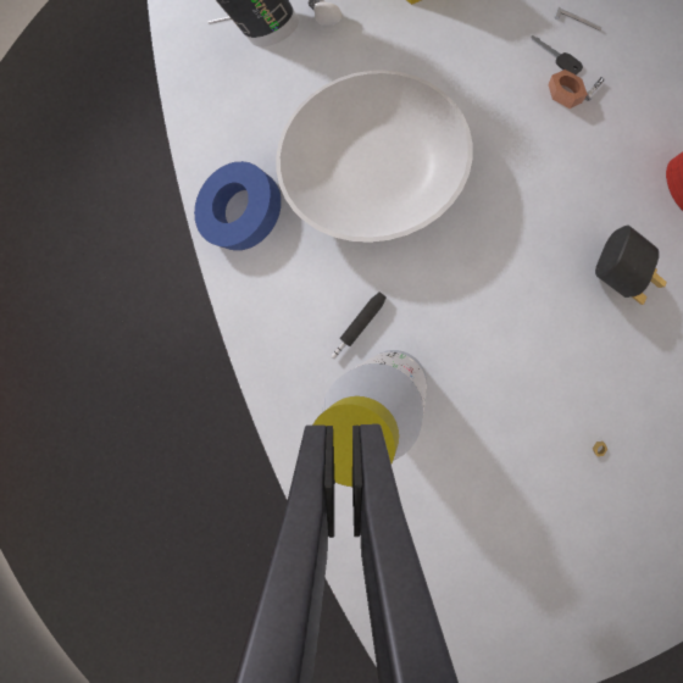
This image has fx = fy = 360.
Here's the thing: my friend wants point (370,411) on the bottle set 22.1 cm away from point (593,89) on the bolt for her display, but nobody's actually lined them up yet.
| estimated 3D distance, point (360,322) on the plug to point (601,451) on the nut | 19.6 cm |
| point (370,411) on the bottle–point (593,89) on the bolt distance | 28.7 cm |
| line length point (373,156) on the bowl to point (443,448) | 20.6 cm |
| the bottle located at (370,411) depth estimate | 11.2 cm |
